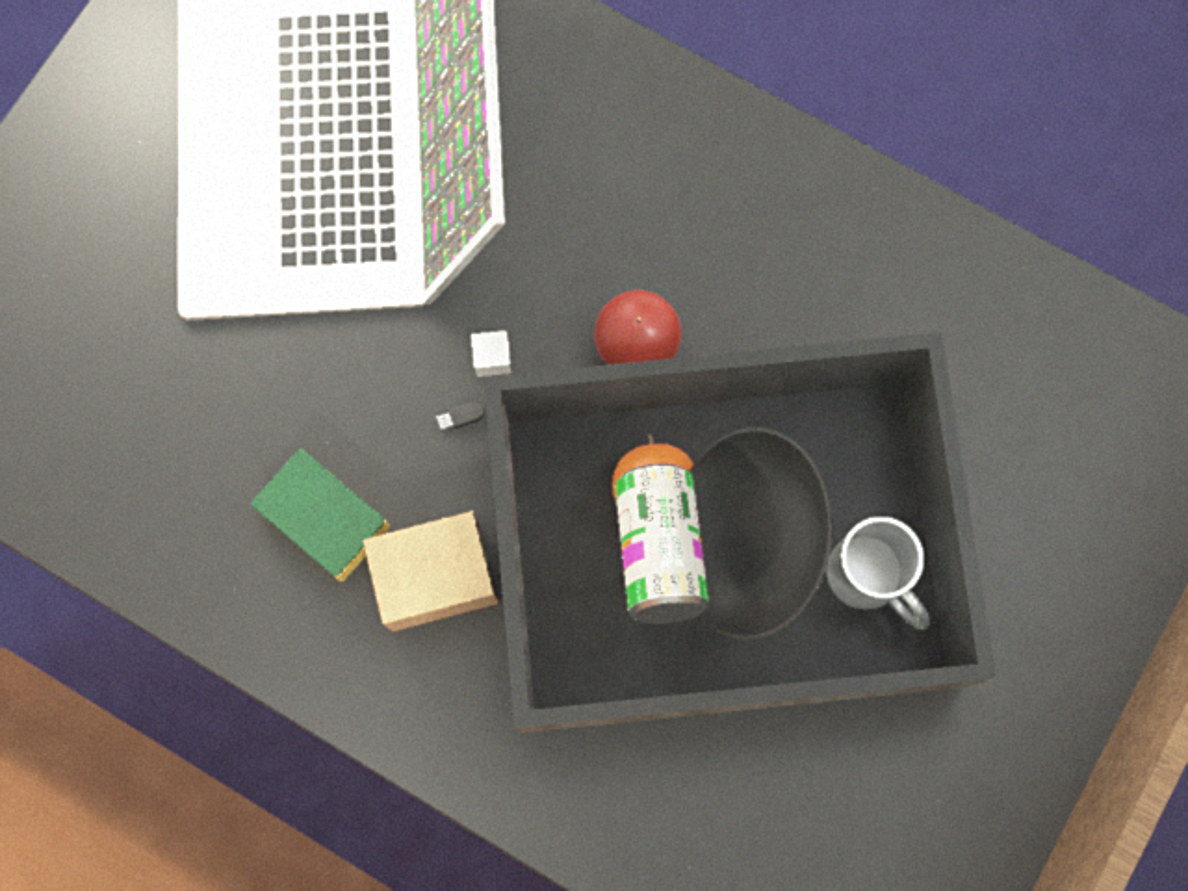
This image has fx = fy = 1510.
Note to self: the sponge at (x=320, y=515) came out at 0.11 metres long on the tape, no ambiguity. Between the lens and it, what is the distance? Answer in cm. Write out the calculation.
Actual size ~ 11.0 cm (from the question)
Opposite edges: (276, 476), (365, 552)
Size in pixels = sqrt((365 - 276)**2 + (552 - 476)**2) = 117 px
Distance = focal length * actual size / size in pixels = 1510 * 11.0 / 117 = 142.0 cm
